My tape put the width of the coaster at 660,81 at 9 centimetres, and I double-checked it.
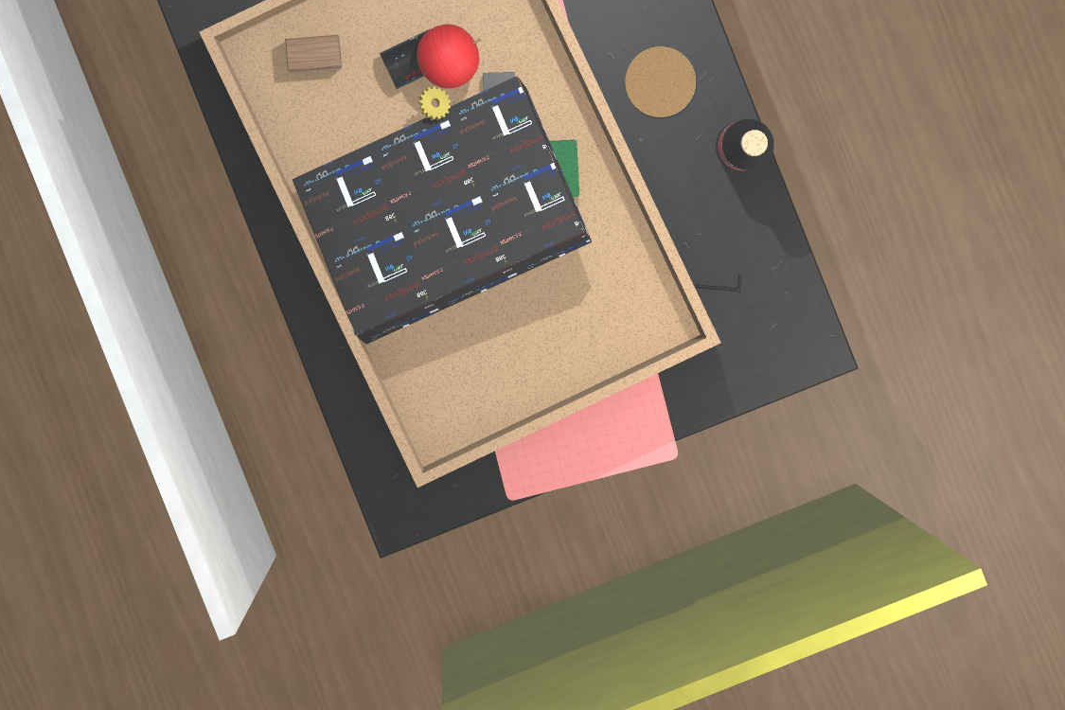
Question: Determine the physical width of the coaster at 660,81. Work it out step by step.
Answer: Physical size = 9.0 cm (given)
There's nothing to calculate: the width is 9.0 cm.
